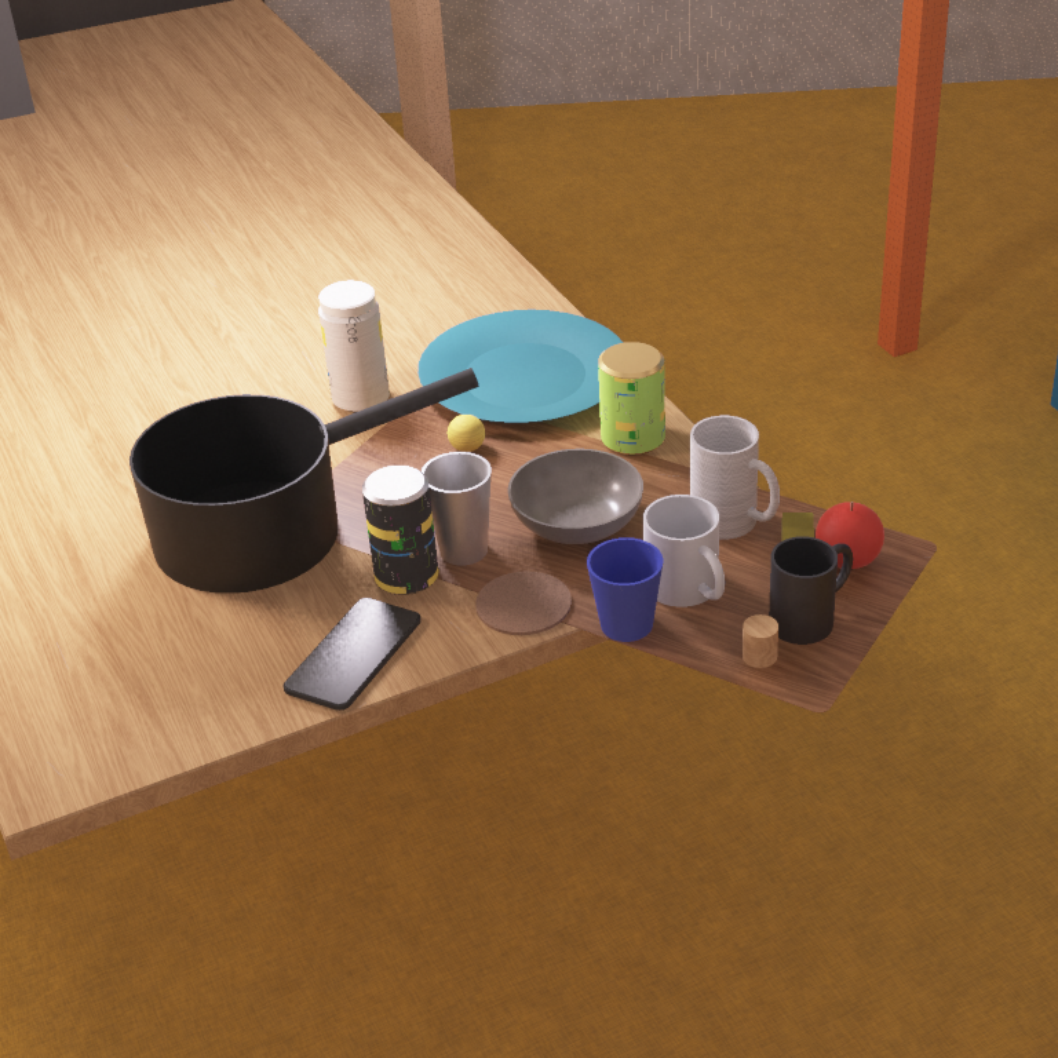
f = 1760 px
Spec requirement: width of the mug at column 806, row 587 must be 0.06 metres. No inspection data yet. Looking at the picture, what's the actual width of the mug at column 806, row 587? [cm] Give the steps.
Depth ≈ 171.4 cm
Opposite edges: (770, 587), (835, 594)
Span in pixels = sqrt((835 - 770)^2 + (594 - 587)^2) = 65 px
Actual span = depth * span in pixels / focal length = 171.4 * 65 / 1760 = 6.3 cm
